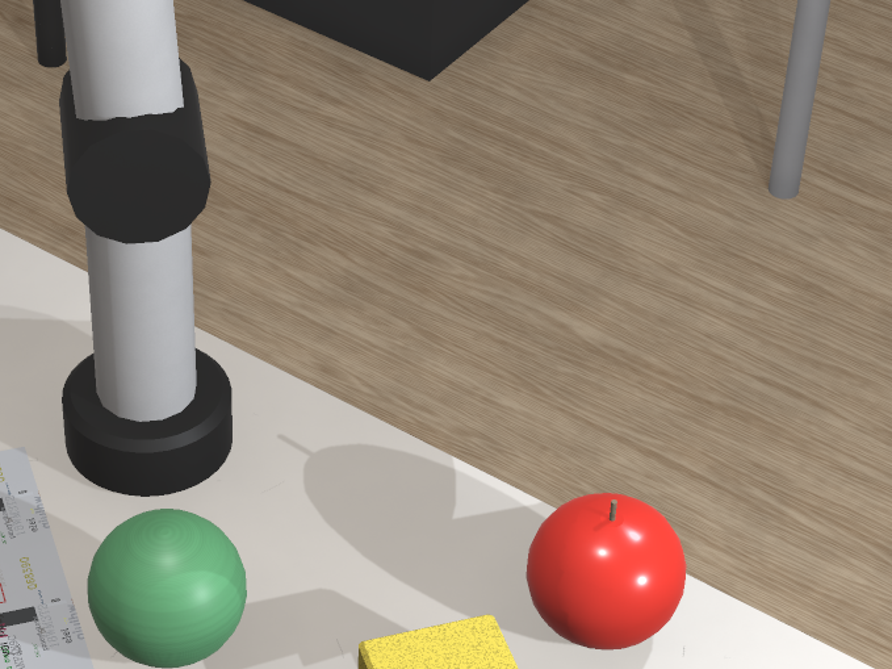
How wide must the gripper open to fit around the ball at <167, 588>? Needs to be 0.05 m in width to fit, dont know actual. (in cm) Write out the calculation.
Depth ≈ 109.3 cm
Edges: (111, 644), (222, 533)
Span in pixels = √((222 - 111)² + (644 - 533)²) = 157 px
Focal length ≈ 2650 px
Real span = depth · span in pixels / focal length = 109.3 · 157 / 2650 = 6.5 cm
